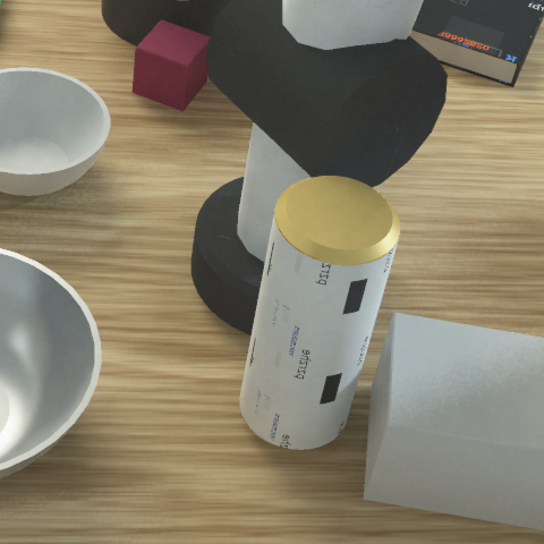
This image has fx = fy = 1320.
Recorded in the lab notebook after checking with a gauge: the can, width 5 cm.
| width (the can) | 5 cm |
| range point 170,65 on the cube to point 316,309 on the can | 26 cm |
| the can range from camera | 54 cm |
